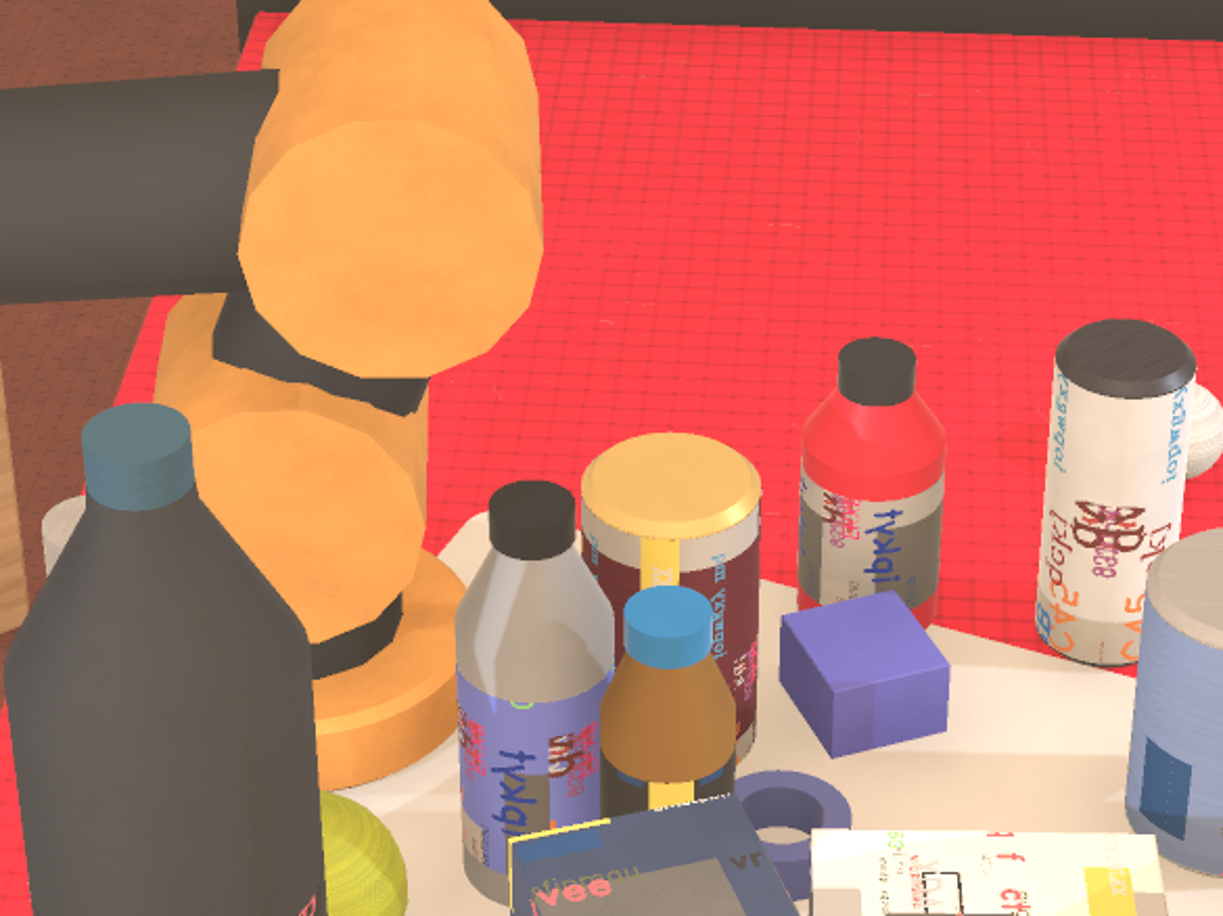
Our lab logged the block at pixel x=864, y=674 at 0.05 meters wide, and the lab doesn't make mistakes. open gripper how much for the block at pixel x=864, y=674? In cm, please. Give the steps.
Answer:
Physical span = 5.0 cm (given)
So the width is 5.0 cm.
